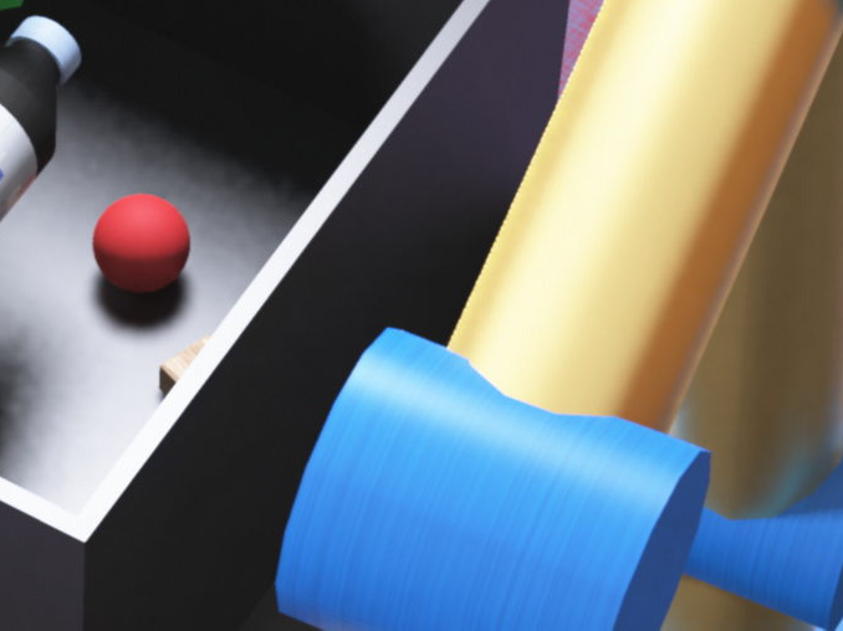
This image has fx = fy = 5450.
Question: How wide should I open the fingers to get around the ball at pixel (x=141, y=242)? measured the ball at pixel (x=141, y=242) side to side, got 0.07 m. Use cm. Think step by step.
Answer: Physical size ≈ 7.0 cm, as given
No estimate is needed, so the answer is 7.0 cm.
